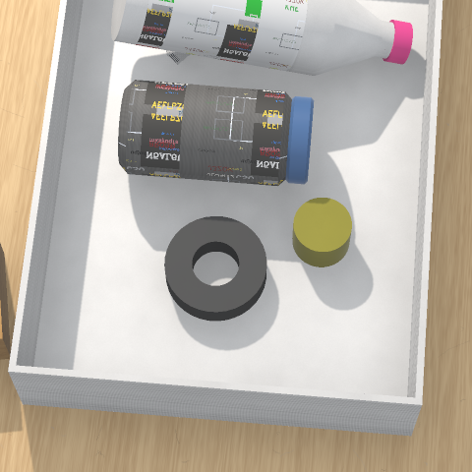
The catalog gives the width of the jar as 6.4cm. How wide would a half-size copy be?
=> 3.2cm.
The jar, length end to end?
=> 12.8cm.
